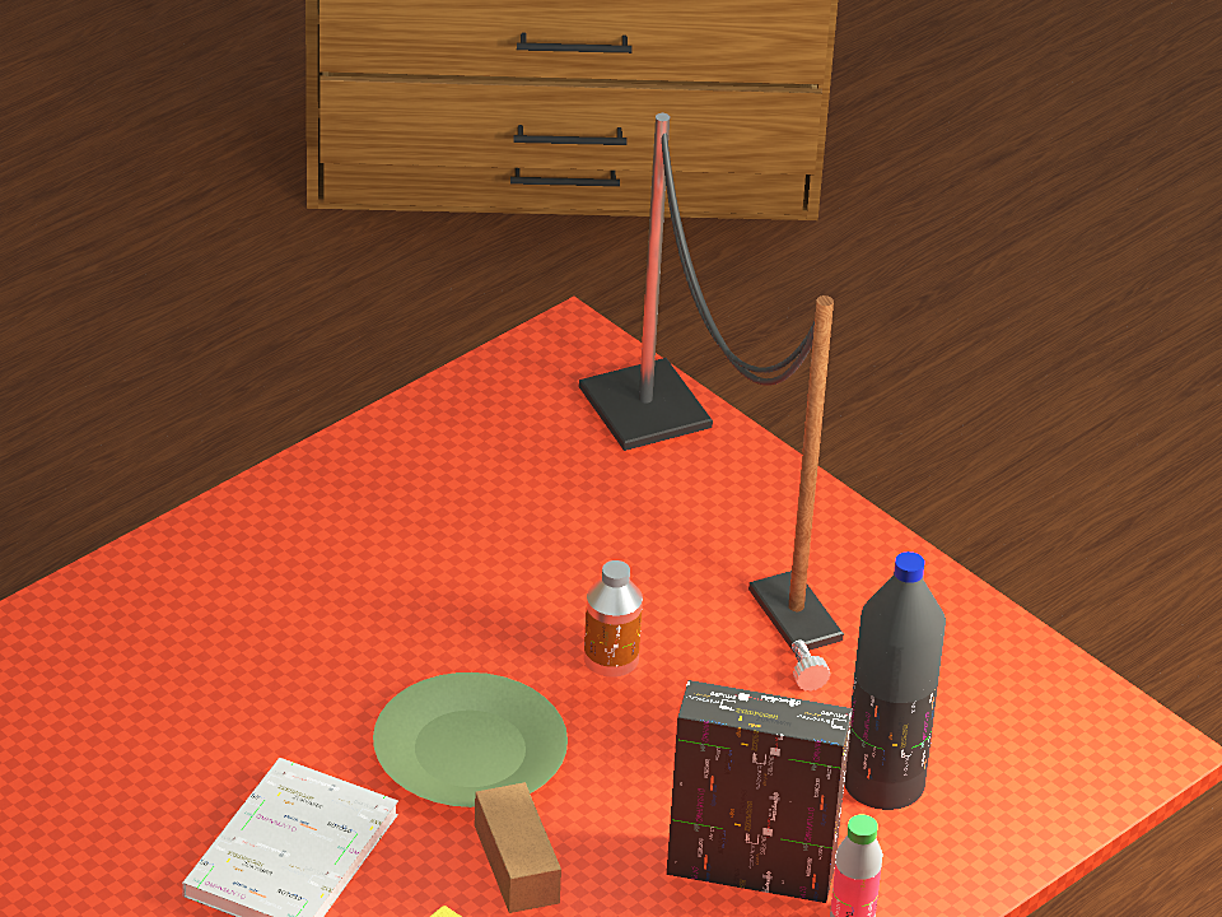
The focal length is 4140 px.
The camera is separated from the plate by 14.5 feet.
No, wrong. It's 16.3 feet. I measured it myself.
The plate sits 16.3 feet from the camera.
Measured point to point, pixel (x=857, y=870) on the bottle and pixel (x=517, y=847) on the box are 1.3 feet apart.
